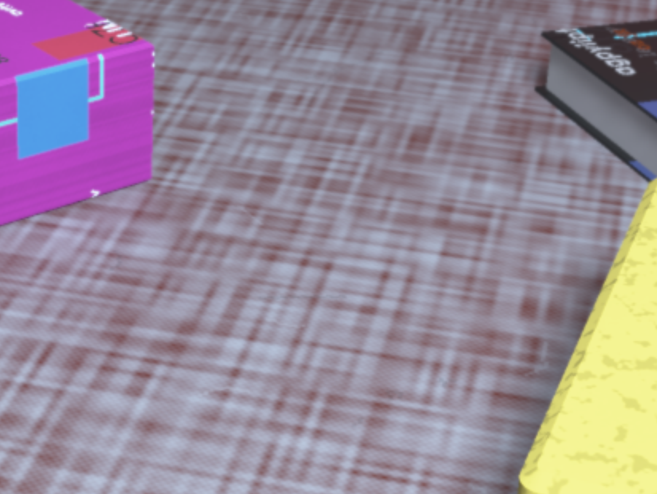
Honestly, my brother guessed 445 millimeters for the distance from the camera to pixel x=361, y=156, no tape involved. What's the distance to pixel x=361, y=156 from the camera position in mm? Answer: 386 millimeters
